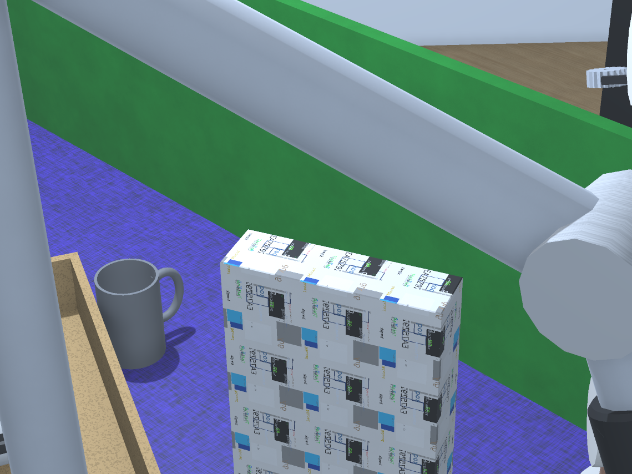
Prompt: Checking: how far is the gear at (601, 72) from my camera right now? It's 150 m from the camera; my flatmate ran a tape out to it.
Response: It looks closer to 145.8 cm, so I'd double-check that 150 m.

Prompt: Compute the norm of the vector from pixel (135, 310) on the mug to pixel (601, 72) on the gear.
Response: 56.8 cm.

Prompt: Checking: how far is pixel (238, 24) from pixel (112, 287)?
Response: 81.5 cm.

